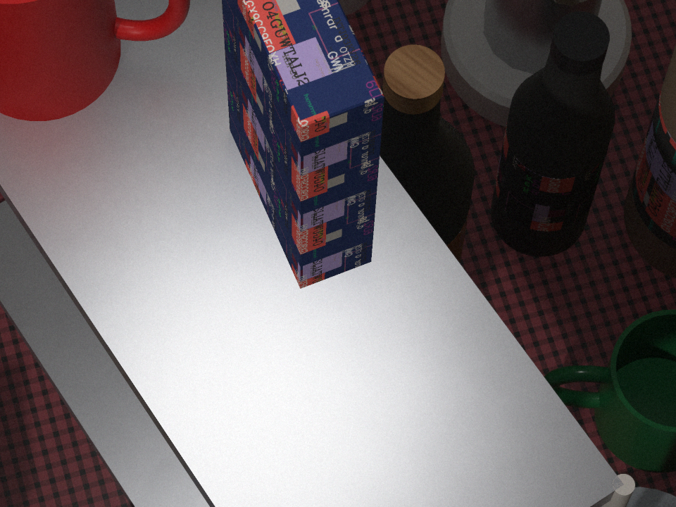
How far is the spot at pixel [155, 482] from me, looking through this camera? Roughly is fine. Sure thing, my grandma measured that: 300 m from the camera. That 300 m doesn't fit this picture. I'd estimate 1.32 m.
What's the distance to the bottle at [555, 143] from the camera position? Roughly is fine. 1.26 m
